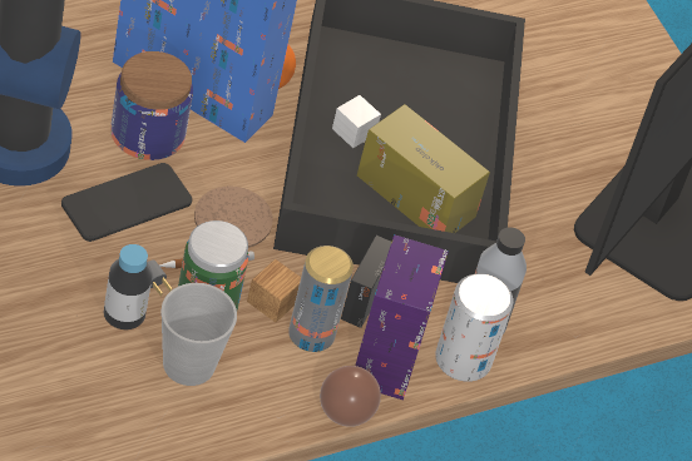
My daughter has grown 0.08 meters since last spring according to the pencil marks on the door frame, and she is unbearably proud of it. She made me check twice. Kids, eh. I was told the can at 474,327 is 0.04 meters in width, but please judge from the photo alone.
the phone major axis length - 0.14 meters
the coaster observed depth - 2.89 meters
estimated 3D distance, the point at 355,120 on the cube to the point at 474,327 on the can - 0.37 meters
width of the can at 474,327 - 0.06 meters
